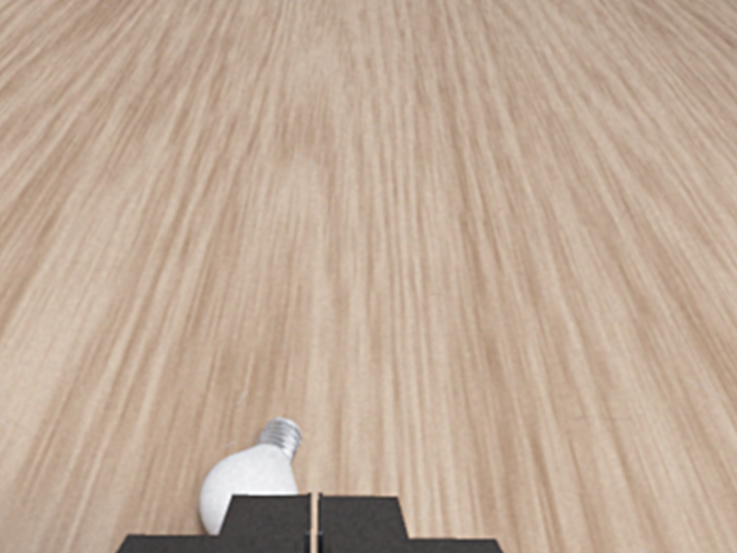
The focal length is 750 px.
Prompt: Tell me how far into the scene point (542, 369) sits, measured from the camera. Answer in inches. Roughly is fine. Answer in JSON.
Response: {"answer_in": 11}

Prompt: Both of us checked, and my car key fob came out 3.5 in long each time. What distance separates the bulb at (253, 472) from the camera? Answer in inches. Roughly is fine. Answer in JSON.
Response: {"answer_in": 7}

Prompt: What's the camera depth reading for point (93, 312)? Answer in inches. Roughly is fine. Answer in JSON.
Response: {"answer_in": 11}

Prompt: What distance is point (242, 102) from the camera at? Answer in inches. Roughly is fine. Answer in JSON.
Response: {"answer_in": 17}

